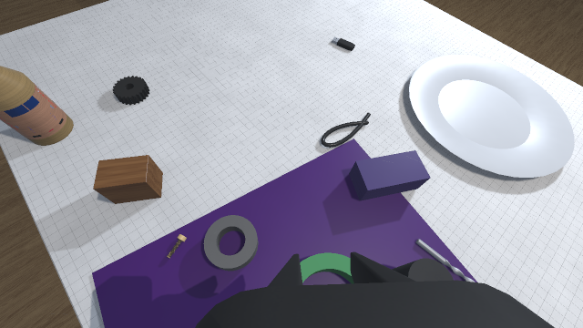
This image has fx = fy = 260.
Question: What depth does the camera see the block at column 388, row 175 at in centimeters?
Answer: 32.2

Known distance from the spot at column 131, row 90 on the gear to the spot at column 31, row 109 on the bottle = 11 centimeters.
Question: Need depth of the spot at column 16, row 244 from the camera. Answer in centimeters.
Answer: 98.2

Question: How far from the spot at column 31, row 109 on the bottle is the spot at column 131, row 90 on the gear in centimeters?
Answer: 11

